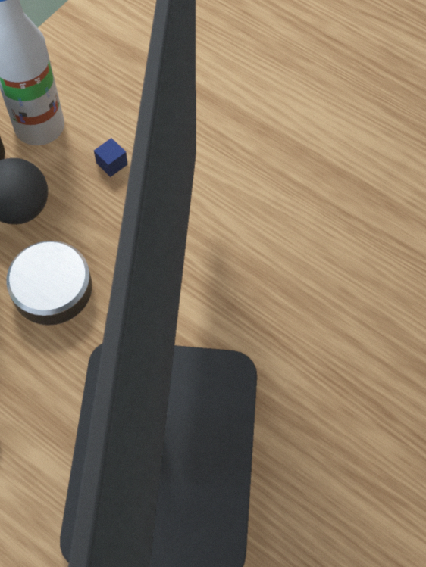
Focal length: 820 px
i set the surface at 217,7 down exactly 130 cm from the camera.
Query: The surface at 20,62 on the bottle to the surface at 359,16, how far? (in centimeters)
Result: I get 57.2 cm.
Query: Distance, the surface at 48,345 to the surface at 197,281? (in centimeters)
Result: Straight line: 21.2 cm.
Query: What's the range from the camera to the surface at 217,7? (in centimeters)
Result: 130 cm.
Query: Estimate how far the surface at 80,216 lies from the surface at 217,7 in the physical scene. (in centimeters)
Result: I get 43.5 cm.
